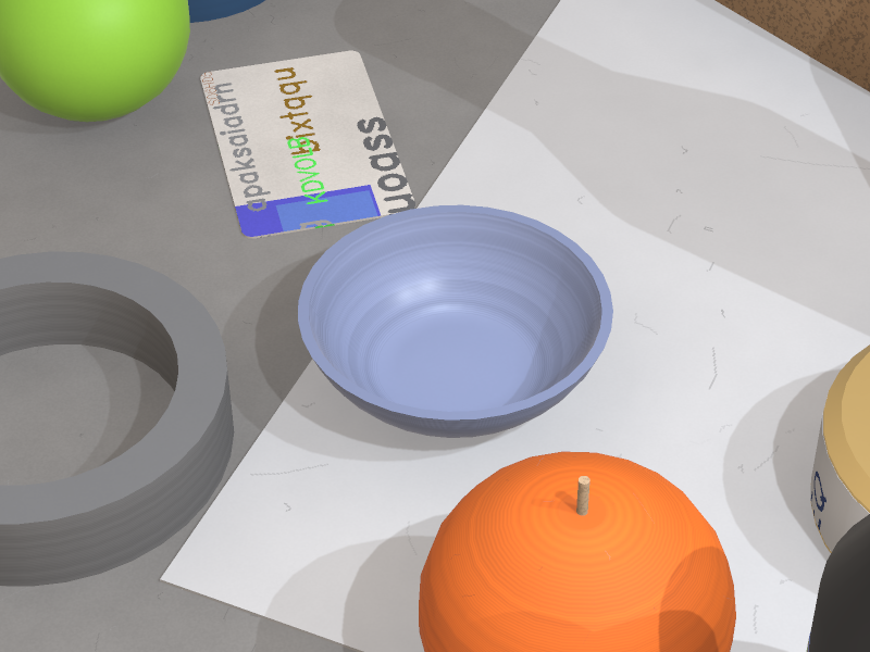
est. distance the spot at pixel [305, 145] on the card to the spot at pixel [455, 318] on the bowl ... 3.8 inches
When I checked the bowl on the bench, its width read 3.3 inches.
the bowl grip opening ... 3.3 inches
